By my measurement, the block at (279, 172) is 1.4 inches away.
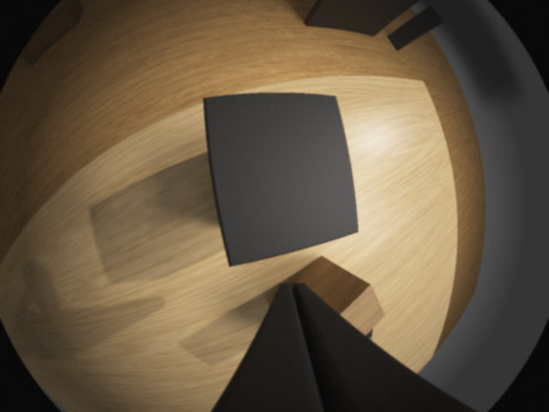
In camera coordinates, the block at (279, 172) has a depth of 1.4 inches.
